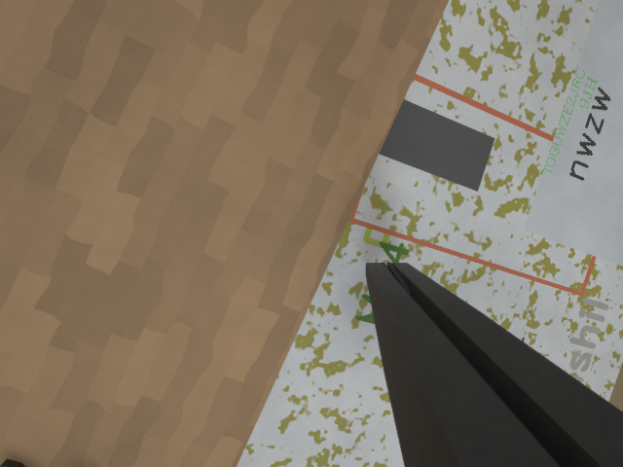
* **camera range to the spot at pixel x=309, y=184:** 12.4 centimeters
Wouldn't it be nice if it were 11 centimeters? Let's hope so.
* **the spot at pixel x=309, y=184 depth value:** 12.4 centimeters
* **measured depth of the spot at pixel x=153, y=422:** 12 centimeters
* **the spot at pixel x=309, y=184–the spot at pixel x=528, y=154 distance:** 11 centimeters
